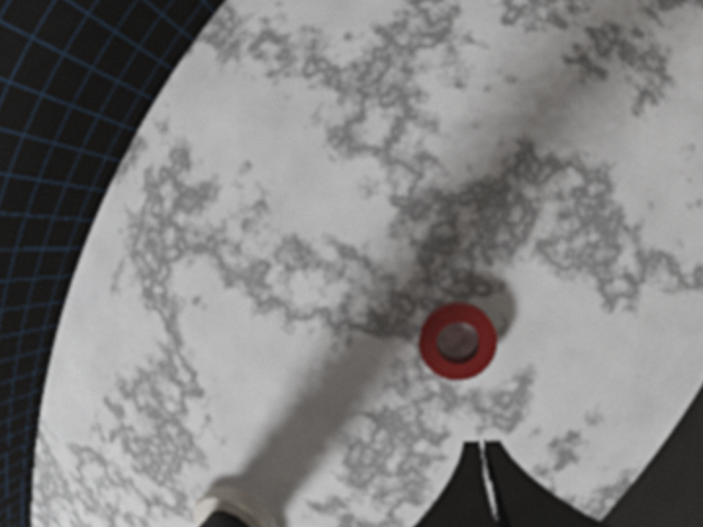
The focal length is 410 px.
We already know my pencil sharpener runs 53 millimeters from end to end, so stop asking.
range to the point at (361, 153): 317 millimeters
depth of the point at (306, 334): 333 millimeters
